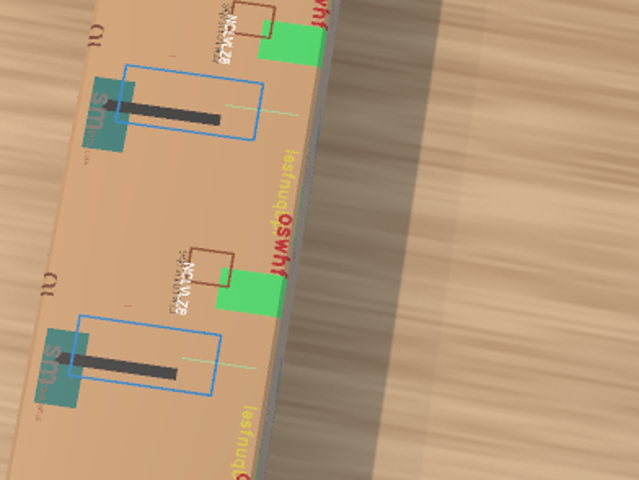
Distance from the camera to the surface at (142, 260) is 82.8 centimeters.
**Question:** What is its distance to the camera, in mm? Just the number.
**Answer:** 828

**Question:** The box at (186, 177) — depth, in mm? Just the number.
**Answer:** 836

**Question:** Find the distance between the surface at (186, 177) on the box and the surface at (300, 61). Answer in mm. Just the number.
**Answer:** 33

